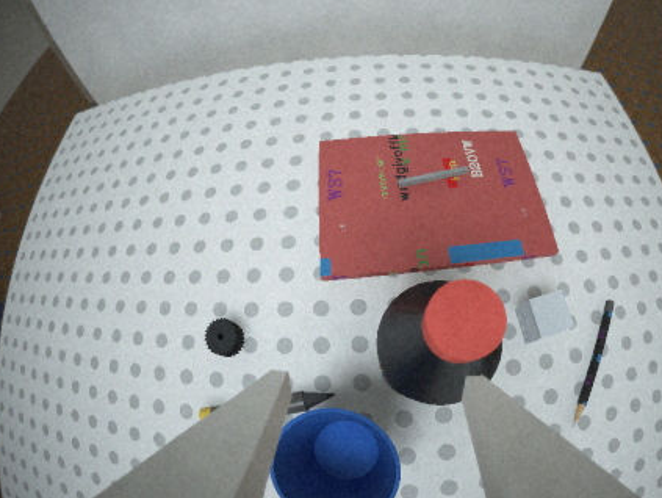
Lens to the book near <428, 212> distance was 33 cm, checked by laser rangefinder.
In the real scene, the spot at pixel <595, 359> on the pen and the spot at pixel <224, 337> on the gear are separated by 35 cm, point to point.
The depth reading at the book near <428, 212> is 33 cm.
